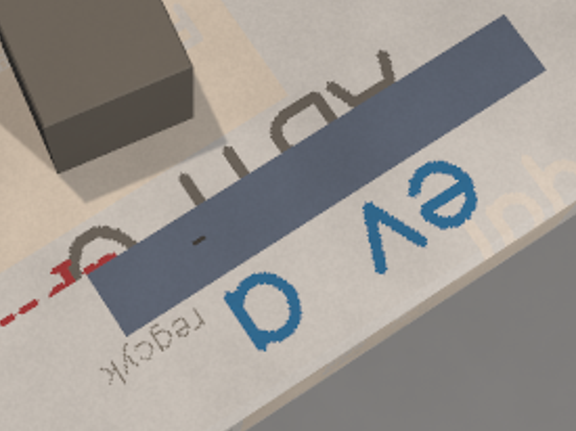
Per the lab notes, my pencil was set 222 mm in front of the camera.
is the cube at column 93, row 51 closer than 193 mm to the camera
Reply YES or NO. NO
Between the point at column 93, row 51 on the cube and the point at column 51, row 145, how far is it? 20 mm
